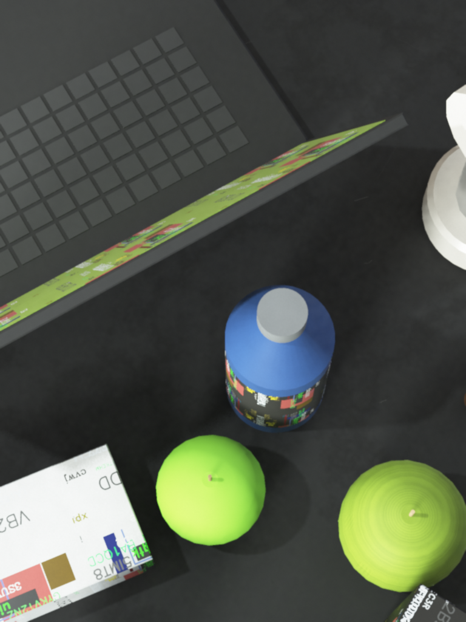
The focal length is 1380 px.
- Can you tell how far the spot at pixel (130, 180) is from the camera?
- 39.4 inches
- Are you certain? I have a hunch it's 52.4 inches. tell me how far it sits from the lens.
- 39.4 inches
